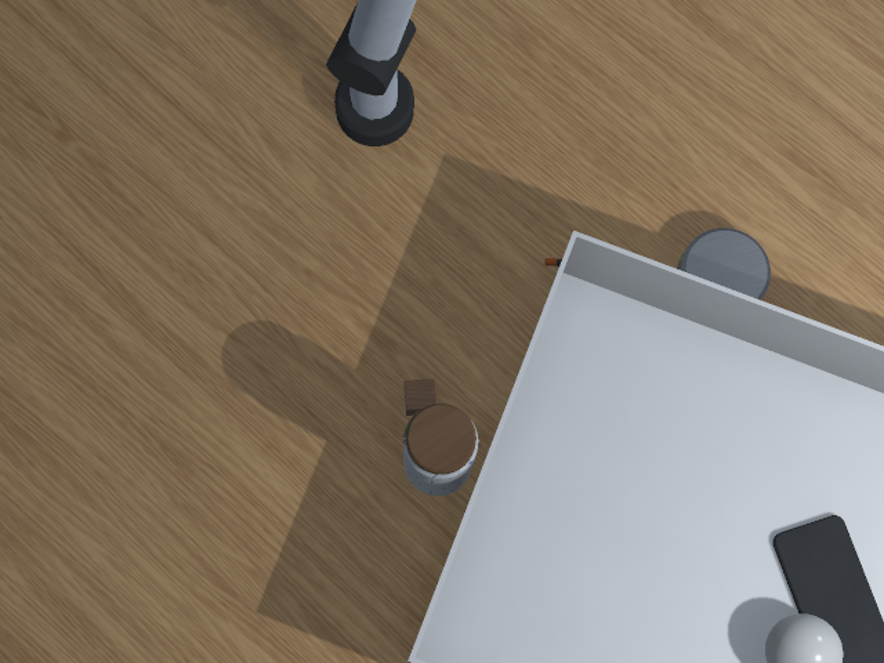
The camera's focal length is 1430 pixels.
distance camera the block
around 1322 mm
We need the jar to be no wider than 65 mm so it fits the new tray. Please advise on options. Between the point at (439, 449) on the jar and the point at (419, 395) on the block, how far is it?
around 138 mm
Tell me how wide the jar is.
around 61 mm
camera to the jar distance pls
around 1191 mm
